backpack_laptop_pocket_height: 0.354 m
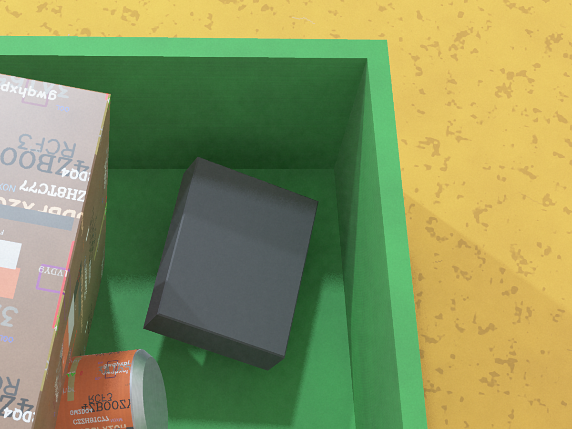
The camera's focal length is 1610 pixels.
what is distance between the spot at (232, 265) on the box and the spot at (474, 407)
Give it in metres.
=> 0.153
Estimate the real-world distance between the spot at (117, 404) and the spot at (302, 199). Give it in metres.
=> 0.171
